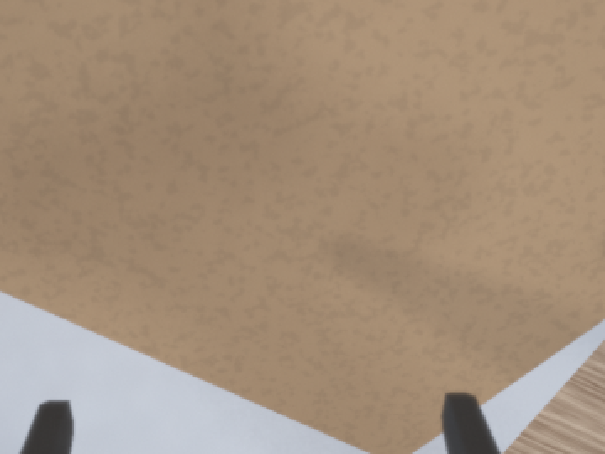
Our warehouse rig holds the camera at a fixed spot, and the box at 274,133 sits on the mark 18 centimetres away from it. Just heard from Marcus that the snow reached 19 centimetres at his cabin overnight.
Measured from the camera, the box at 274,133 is 18 centimetres away.
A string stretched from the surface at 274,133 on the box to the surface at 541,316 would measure 9 centimetres.
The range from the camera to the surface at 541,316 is 22 centimetres.
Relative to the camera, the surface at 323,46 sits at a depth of 17 centimetres.
